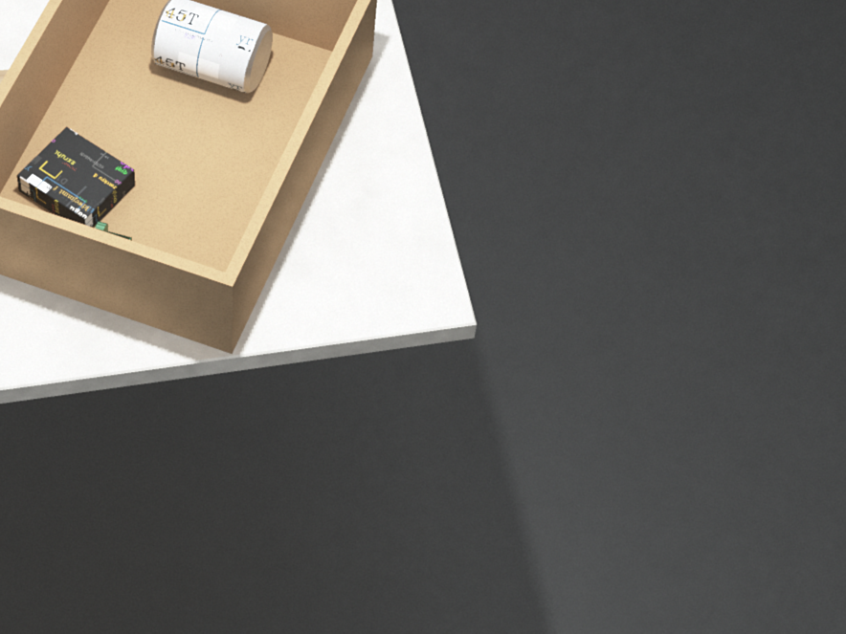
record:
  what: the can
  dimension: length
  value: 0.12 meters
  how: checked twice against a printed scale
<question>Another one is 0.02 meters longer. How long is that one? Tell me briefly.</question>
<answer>It works out to 0.14 meters.</answer>
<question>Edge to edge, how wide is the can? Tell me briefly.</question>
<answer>0.07 meters</answer>
